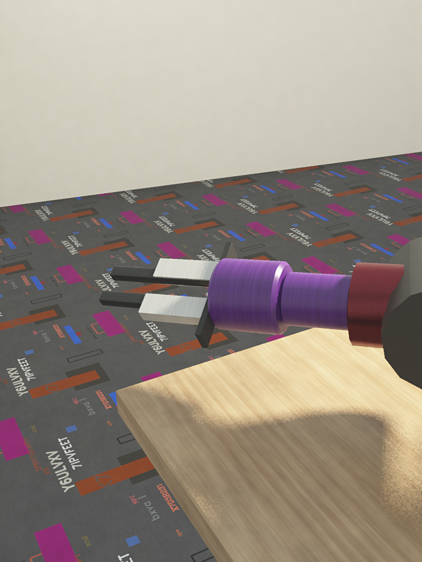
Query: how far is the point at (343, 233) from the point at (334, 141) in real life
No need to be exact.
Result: 36 inches
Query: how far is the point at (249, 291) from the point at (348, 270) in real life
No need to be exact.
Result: 74 inches
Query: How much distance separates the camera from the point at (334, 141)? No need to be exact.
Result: 136 inches
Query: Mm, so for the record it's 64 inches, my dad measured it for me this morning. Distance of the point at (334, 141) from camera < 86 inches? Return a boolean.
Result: True
